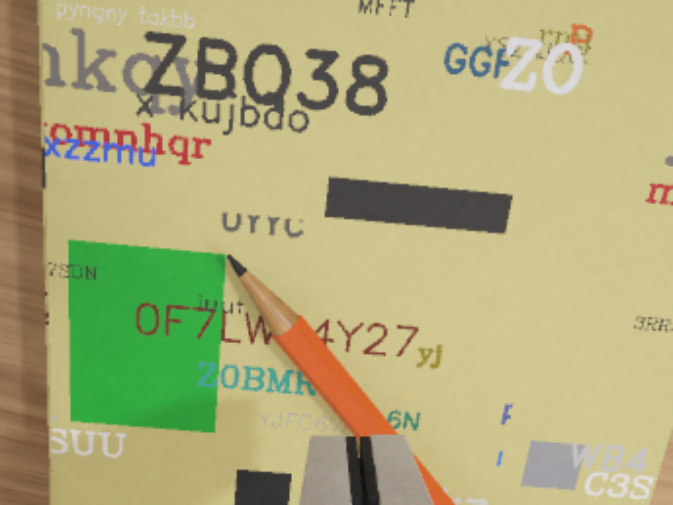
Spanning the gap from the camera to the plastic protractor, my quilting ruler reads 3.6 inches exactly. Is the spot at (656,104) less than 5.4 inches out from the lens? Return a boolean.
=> False
